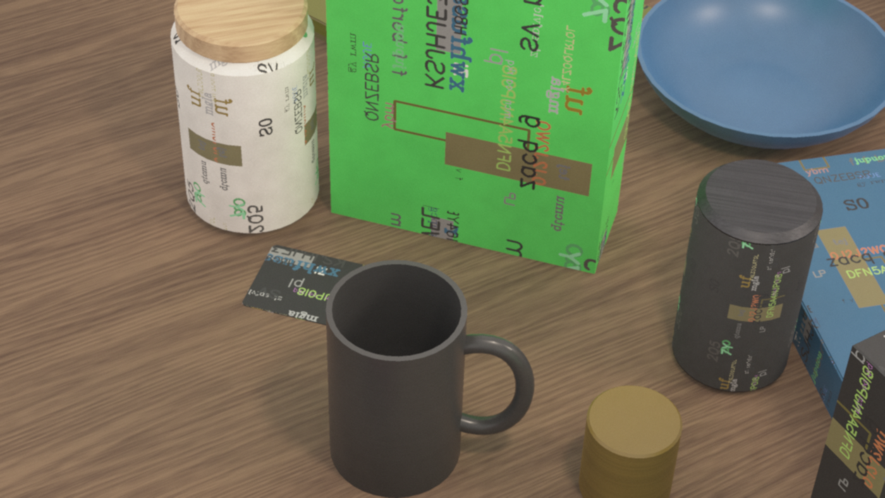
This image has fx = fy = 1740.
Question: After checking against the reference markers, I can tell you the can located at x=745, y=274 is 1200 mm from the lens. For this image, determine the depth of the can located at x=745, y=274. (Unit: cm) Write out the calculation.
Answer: Distance from the camera: about 120.0 cm (as stated)
There's nothing to calculate: the depth is 120.0 cm.
